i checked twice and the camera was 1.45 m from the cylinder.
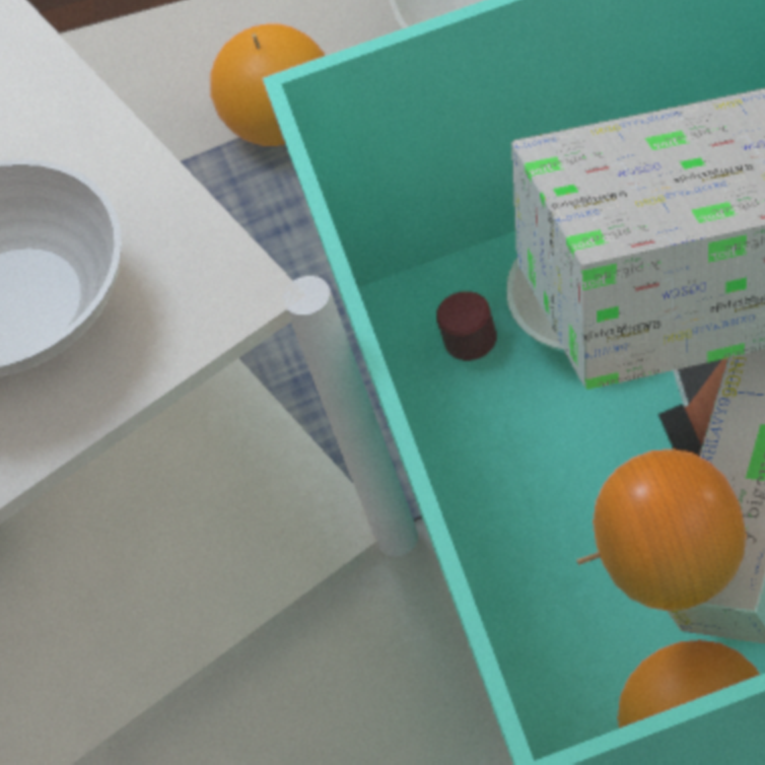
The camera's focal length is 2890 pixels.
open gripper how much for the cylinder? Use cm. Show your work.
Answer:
Depth: about 145.0 cm (from the question)
Edge pixels: (440, 334), (492, 317)
Size in the image = sqrt((492 - 440)^2 + (334 - 317)^2) = 55 px
Actual size = depth * size in the image / focal length = 145.0 * 55 / 2890 = 2.8 cm
